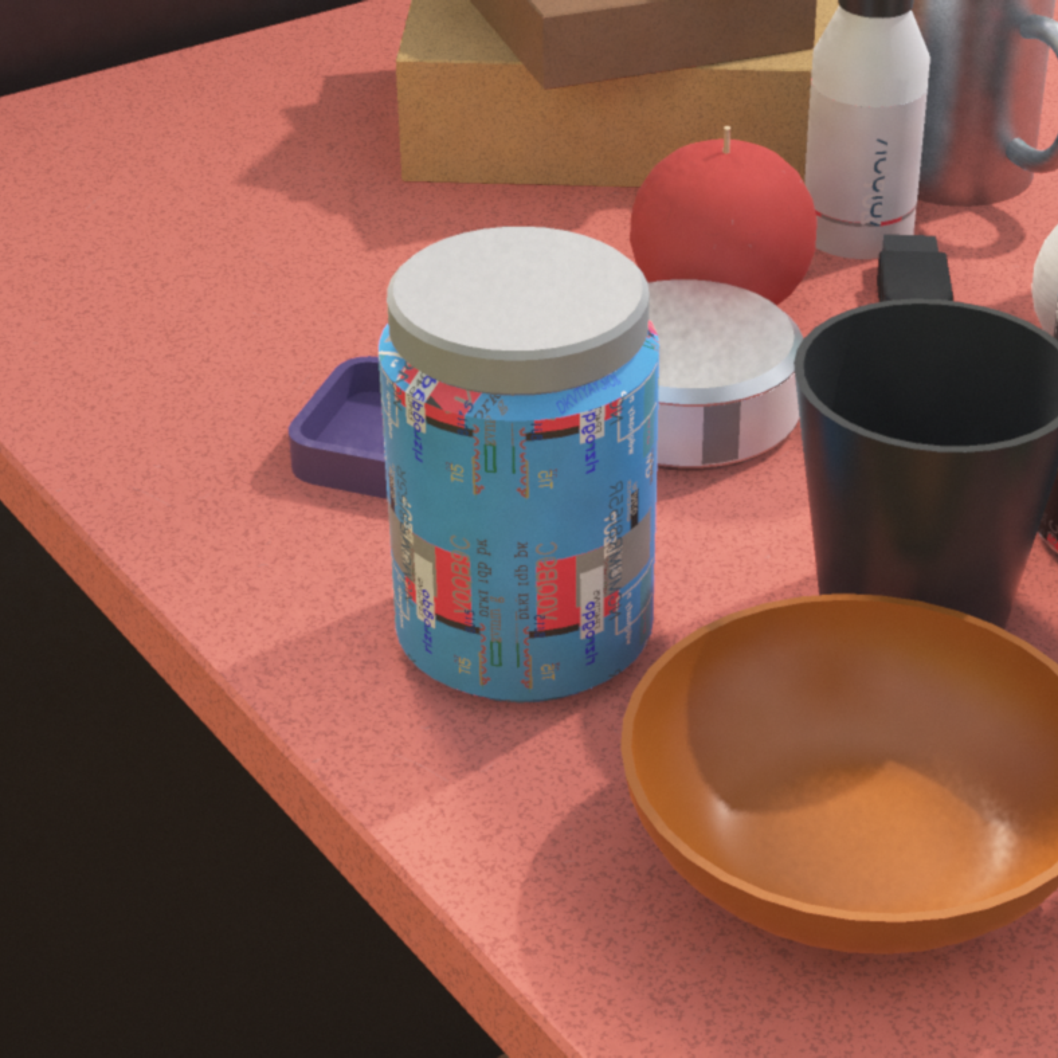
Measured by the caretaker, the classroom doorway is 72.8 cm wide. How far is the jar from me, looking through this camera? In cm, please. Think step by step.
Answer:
Actual size ≈ 14.5 cm
Edge pixels: (518, 227), (518, 701)
Apparent size = 701 - 227 = 474 px
Focal length ≈ 2300 px
Depth = focal length × actual size / apparent size = 2300 × 14.5 / 474 = 70.4 cm
